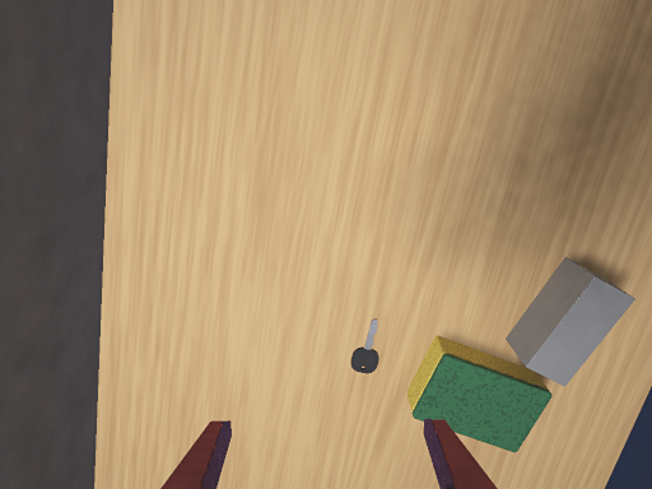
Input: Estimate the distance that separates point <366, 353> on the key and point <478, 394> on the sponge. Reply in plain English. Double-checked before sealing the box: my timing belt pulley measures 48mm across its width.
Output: Somewhere around 104mm.
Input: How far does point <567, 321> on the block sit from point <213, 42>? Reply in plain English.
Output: About 357mm.
